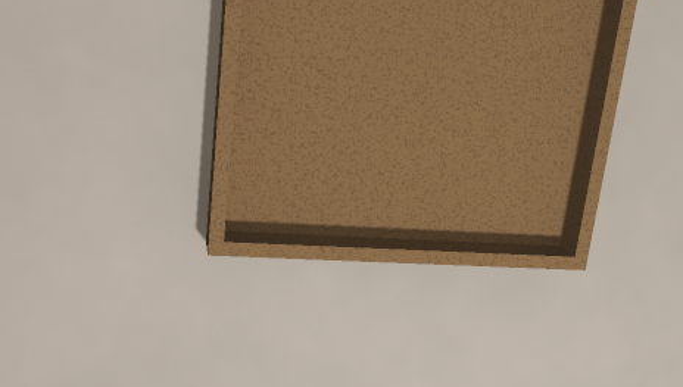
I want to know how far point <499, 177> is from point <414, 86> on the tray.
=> 60 mm
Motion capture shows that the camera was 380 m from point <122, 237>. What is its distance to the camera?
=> I think there's been a mix-up: it looks like 381 mm, not 380 m.
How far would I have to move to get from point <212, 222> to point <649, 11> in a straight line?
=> 217 mm
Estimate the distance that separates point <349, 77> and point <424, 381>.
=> 155 mm
